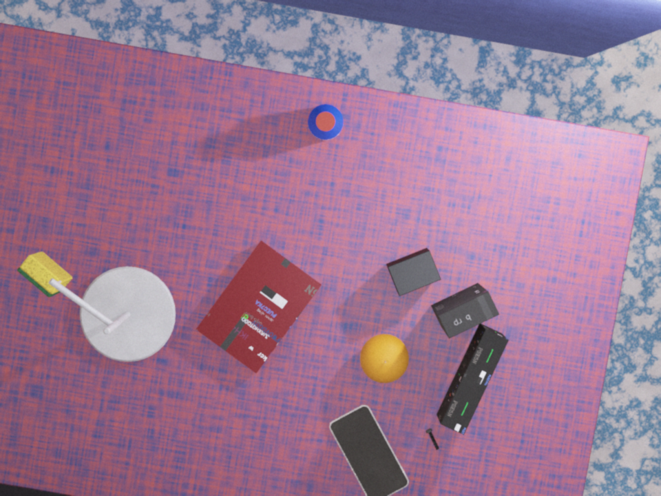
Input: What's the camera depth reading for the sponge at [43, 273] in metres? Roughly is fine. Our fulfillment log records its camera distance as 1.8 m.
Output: 1.8
